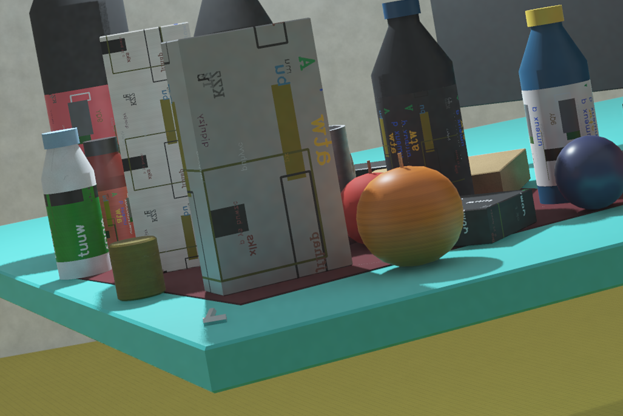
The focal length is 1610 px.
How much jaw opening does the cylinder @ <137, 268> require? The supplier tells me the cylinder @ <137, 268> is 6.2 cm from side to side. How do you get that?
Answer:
Actual size ≈ 6.2 cm (your figure)
No estimate is needed, so the answer is 6.2 cm.
